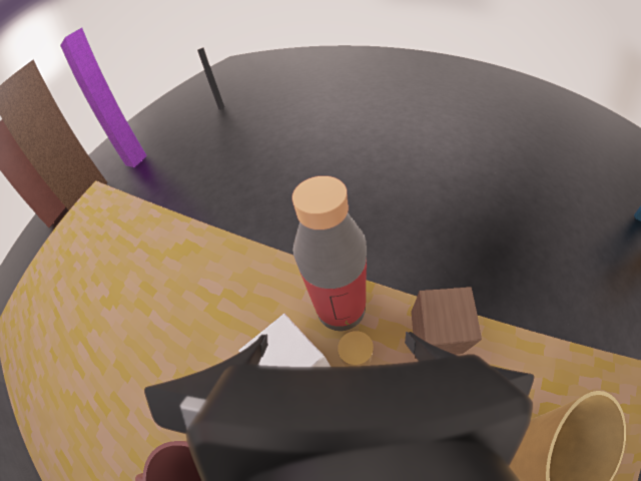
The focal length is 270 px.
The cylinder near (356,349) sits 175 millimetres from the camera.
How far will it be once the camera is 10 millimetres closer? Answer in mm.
165

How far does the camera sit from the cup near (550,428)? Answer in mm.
82

